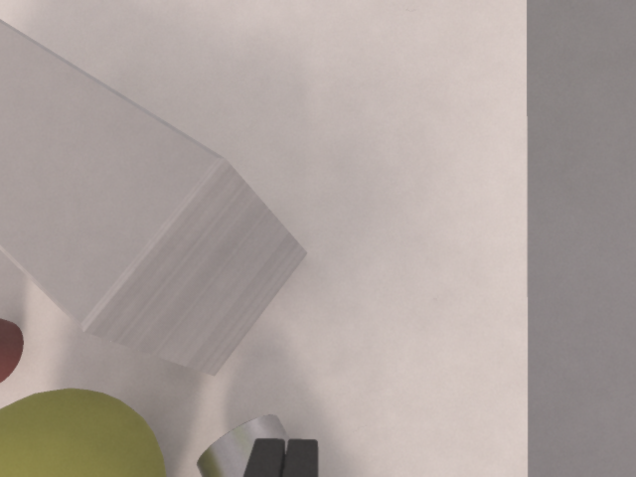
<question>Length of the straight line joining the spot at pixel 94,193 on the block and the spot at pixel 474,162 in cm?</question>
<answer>12</answer>
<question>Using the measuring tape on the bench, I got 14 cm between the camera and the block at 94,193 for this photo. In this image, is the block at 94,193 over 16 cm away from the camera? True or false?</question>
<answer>false</answer>
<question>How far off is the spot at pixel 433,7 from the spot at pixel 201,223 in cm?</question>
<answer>14</answer>
